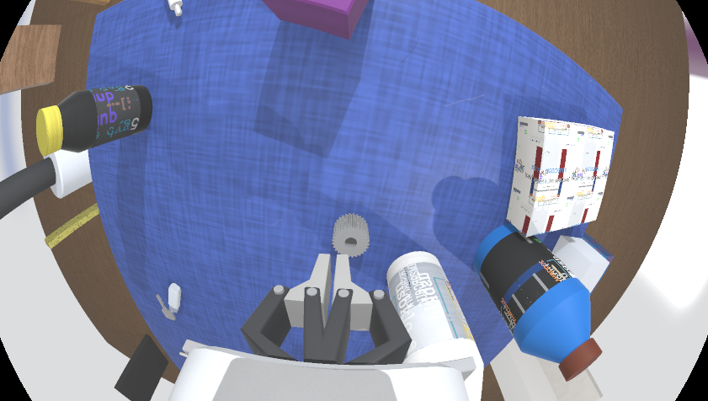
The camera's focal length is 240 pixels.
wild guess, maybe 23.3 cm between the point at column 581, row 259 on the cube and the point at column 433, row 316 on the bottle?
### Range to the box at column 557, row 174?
12.7 cm

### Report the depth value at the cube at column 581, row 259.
15.2 cm

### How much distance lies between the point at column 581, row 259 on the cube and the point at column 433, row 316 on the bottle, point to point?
18.1 cm

